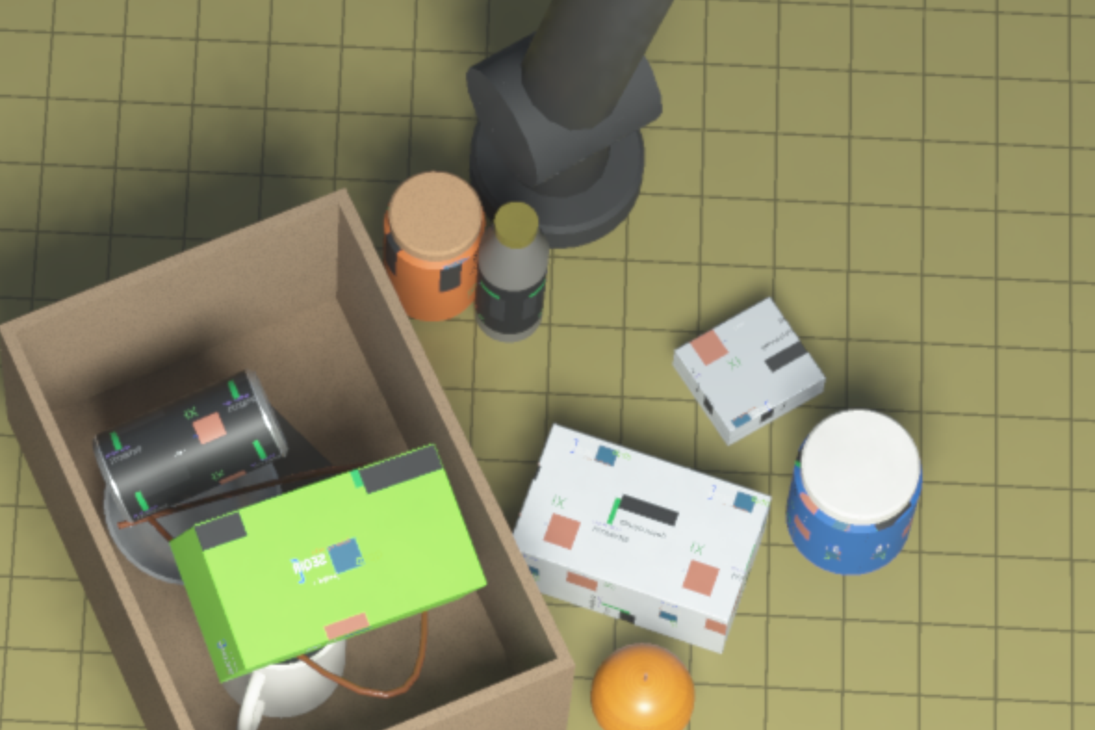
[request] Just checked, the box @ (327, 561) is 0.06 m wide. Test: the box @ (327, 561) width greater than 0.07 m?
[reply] no
